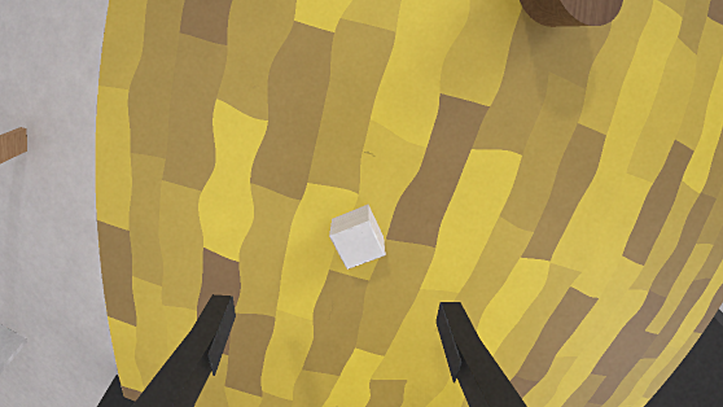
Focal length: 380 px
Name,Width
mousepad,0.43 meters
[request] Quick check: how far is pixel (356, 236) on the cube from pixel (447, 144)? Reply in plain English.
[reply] Just about 0.07 meters.
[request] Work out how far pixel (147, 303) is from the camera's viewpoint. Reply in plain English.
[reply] Estimated at 0.25 meters.
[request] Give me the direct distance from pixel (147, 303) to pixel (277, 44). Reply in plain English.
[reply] I get 0.209 meters.
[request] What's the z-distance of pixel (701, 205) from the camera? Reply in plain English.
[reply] Approximately 0.218 meters.
